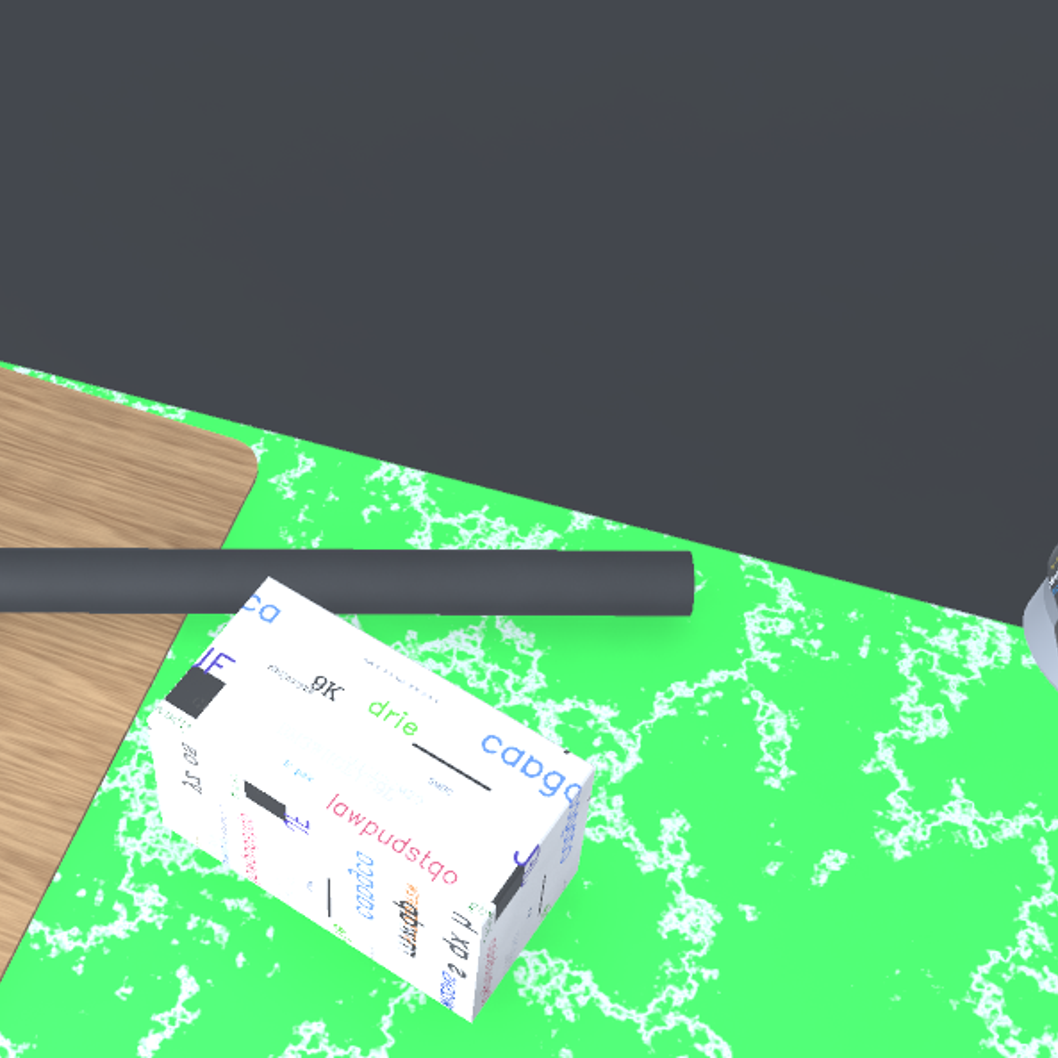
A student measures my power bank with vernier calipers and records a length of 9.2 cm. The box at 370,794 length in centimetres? around 15 cm
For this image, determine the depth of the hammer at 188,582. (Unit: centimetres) around 82 cm
